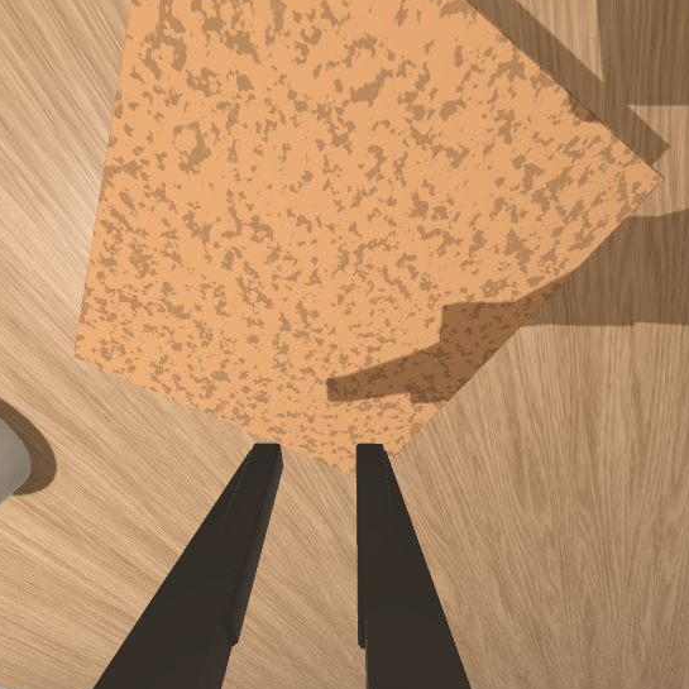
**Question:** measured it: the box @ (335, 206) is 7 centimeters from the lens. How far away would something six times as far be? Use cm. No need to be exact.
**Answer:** 42 centimeters.

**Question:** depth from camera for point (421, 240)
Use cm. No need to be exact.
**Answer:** Roughly 7 centimeters.

